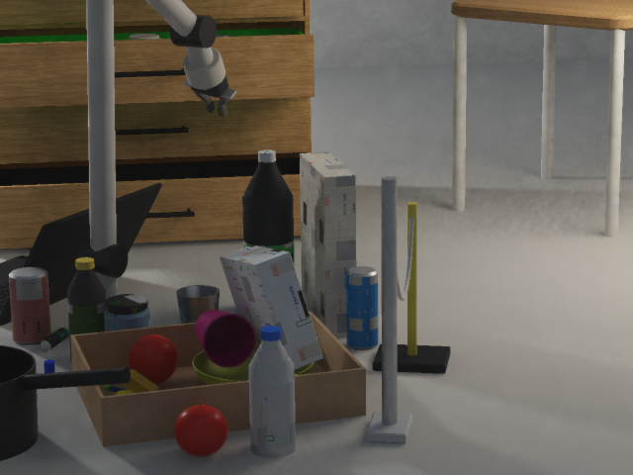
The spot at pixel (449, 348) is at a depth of 2.82 m.
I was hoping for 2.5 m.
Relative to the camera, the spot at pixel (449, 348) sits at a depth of 2.82 m.
